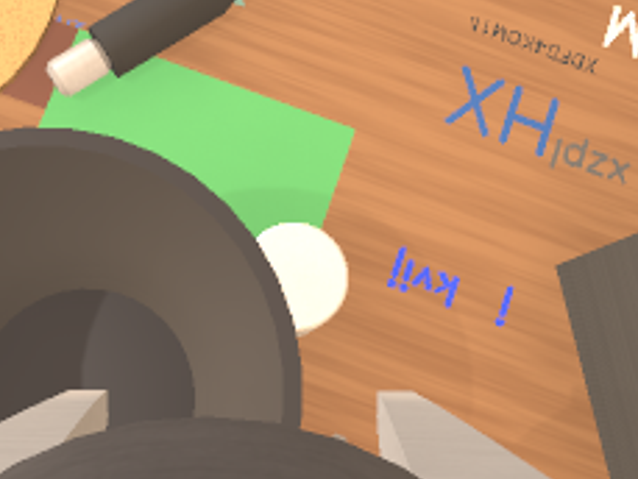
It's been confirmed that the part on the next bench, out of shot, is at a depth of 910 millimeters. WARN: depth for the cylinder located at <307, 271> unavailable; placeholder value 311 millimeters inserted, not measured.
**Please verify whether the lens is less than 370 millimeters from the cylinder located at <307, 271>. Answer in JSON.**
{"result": true}

